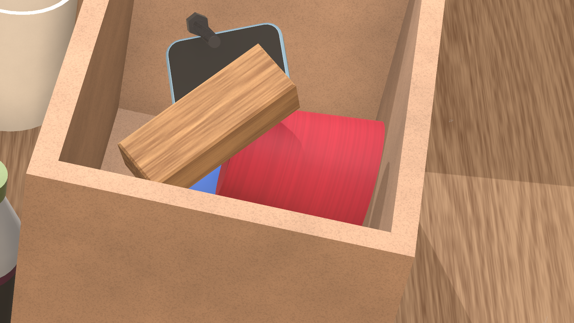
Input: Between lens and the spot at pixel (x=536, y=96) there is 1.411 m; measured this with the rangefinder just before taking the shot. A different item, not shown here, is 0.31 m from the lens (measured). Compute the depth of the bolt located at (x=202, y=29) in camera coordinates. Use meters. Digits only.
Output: 1.194
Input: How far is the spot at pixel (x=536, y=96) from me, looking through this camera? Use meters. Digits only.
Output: 1.411
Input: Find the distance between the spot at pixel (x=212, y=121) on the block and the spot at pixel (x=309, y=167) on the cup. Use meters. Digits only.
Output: 0.064
